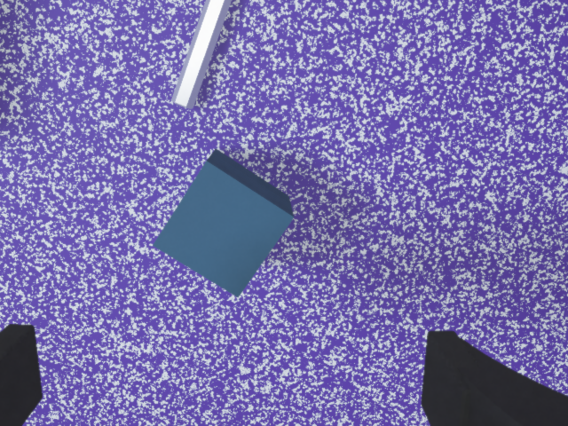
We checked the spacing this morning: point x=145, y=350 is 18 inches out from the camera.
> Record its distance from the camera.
18 inches
